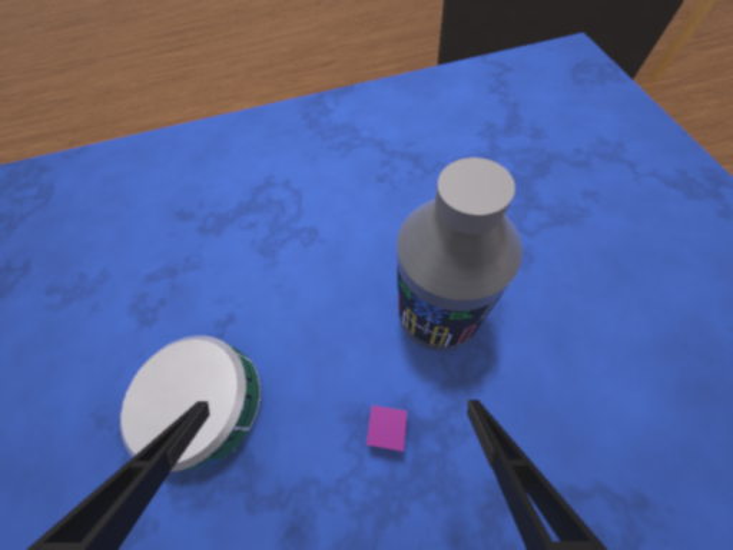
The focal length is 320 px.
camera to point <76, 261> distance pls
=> The camera is 31 cm from point <76, 261>.
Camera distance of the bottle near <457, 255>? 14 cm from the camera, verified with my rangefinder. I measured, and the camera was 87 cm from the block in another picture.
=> 14 cm, going by the figure you gave.
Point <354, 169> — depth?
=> The camera is 33 cm from point <354, 169>.
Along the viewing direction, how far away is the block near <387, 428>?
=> It's 20 cm away.
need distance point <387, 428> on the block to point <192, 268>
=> I get 22 cm.
